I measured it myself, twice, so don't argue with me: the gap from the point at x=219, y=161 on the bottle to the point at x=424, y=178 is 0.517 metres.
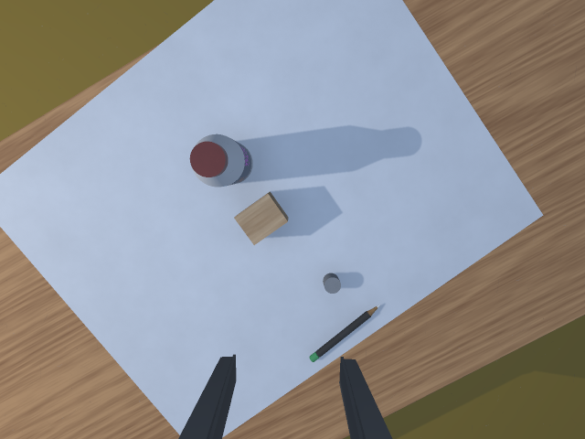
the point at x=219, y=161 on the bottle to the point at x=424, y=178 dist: 0.517 metres
